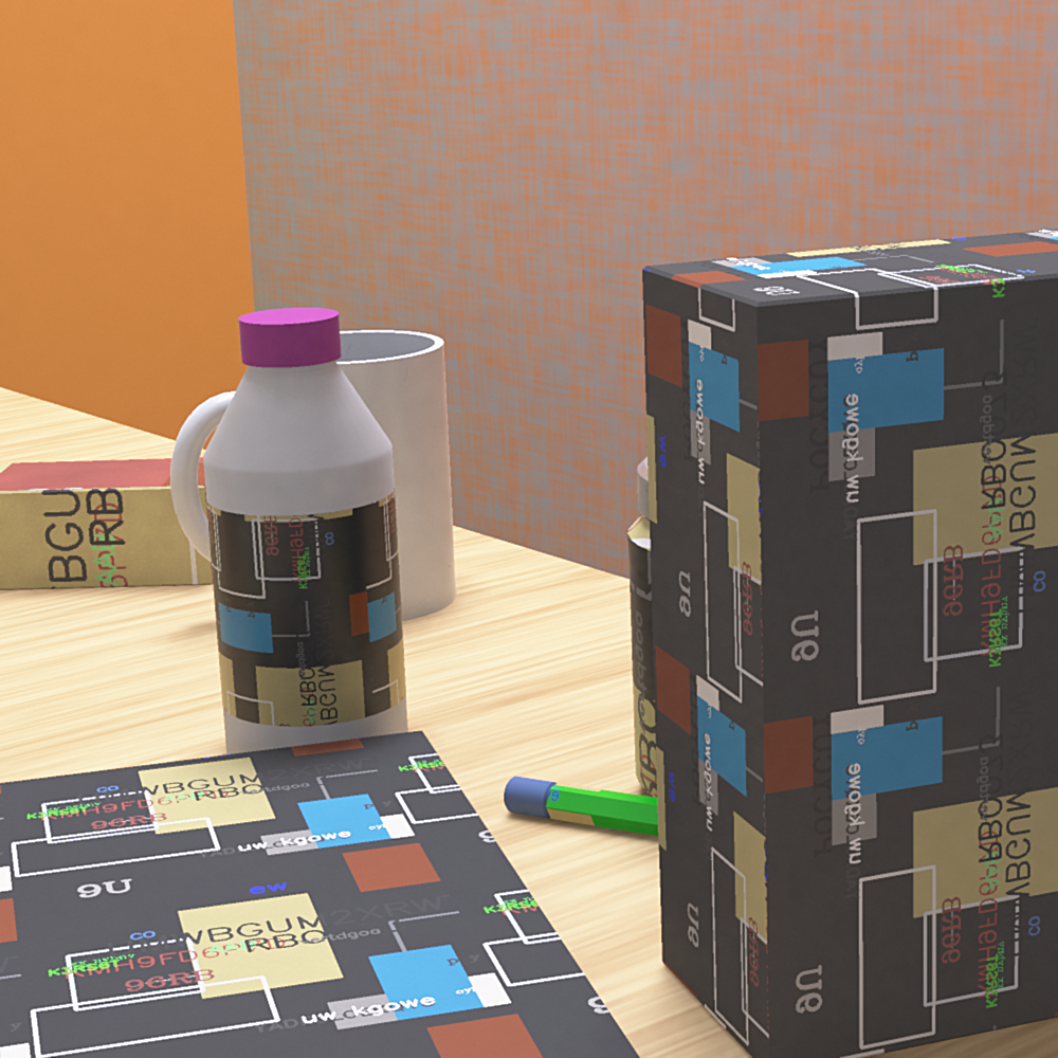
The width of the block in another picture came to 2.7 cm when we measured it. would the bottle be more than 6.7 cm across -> No.
